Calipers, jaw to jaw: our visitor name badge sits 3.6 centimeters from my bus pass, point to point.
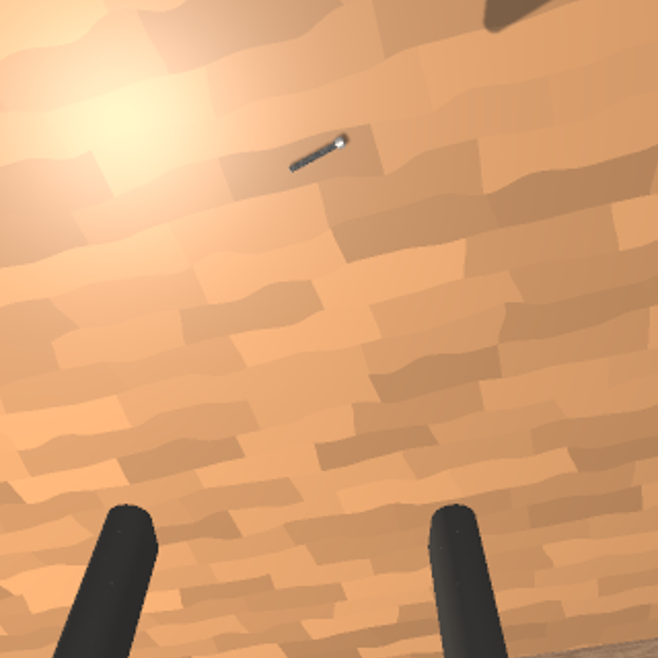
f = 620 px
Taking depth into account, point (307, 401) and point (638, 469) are 25.8 centimeters apart.
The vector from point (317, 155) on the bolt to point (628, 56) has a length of 16.4 centimeters.
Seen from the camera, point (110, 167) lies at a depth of 34.7 centimeters.
